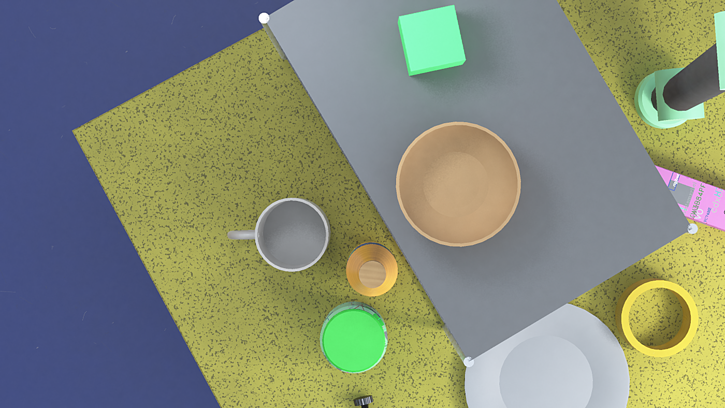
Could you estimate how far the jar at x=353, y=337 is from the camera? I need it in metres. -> 1.86
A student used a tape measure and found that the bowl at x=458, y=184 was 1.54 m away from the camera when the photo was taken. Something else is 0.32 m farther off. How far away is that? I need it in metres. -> 1.86
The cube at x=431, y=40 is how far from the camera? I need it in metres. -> 1.49
